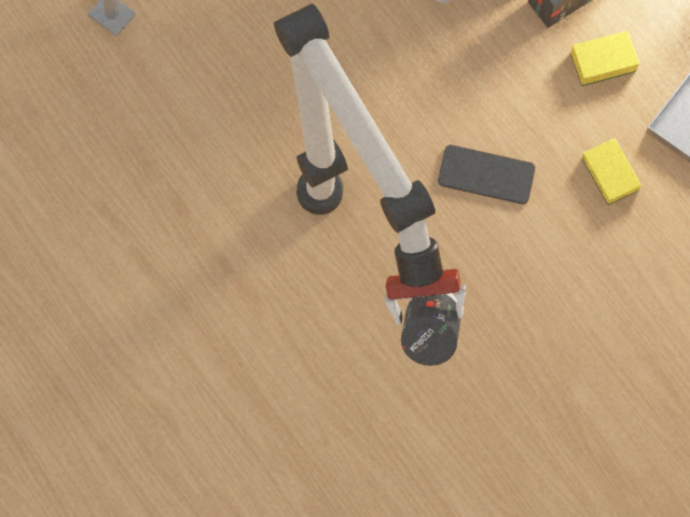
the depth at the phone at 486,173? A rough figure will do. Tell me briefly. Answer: It's about 4.6m away.
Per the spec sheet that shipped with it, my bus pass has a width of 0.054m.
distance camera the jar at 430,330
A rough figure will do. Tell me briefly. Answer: Estimated at 4.2m.
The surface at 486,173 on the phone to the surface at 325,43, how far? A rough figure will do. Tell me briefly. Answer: It comes to 0.6m.
